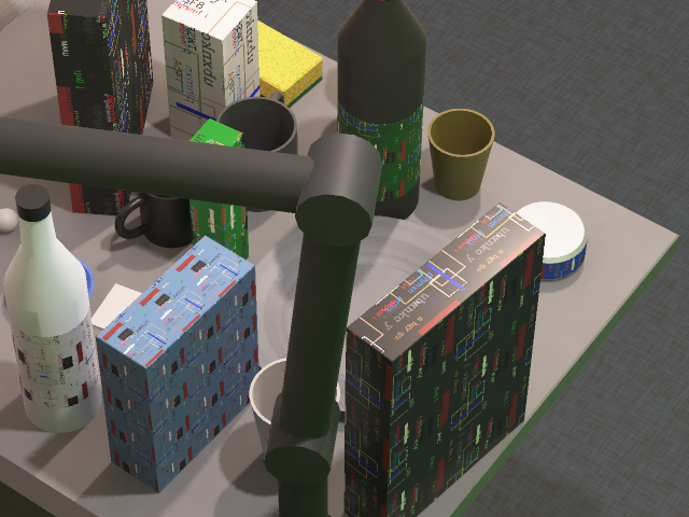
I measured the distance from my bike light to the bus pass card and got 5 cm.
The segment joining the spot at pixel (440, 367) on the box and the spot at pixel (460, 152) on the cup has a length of 48 cm.
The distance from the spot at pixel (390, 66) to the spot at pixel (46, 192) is 39 cm.
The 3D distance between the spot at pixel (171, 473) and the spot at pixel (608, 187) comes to 139 cm.
